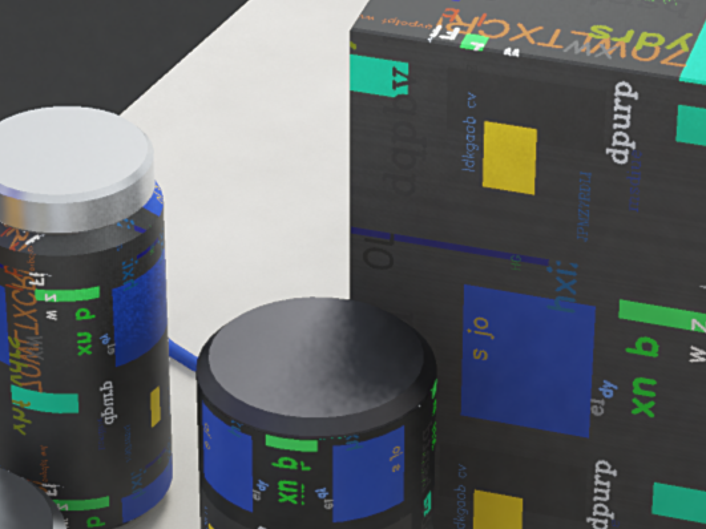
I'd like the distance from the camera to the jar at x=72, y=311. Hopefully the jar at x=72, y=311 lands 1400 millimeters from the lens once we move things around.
Approximately 1089 millimeters

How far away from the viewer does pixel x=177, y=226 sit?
Approximately 1310 millimeters

